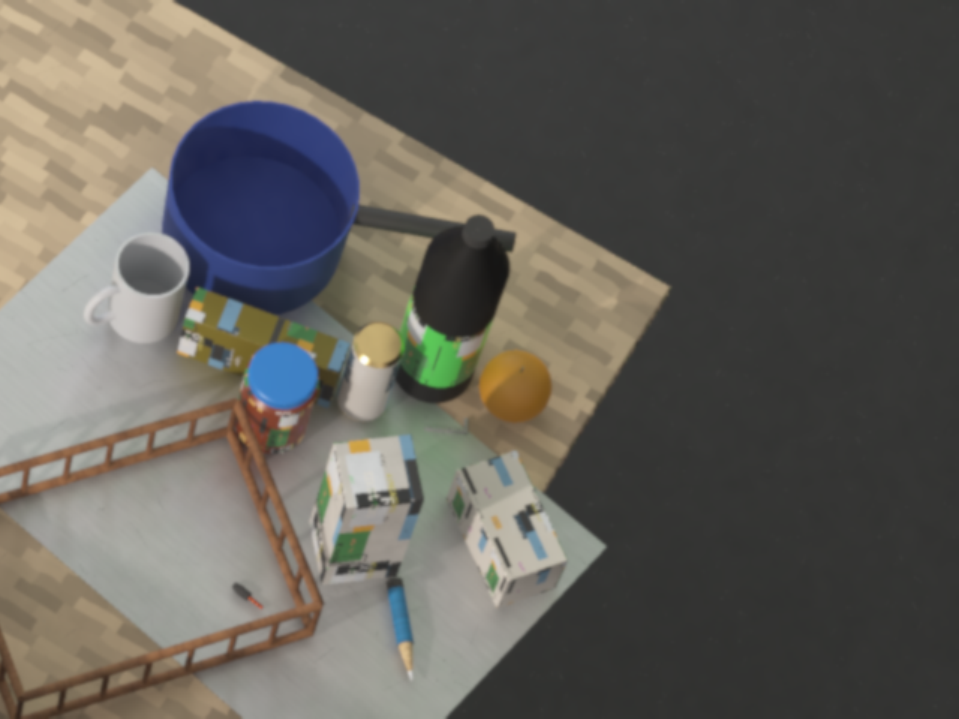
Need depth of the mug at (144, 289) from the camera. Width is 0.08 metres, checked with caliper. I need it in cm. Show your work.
True size = 8.0 cm (from the question)
Endpoints: (112, 273), (180, 301)
Size in the image = sqrt((180 - 112)**2 + (301 - 273)**2) = 74 px
Focal length ~ 4330 px
Distance from the camera = focal length * true size / size in the image = 4330 * 8.0 / 74 = 468.1 cm
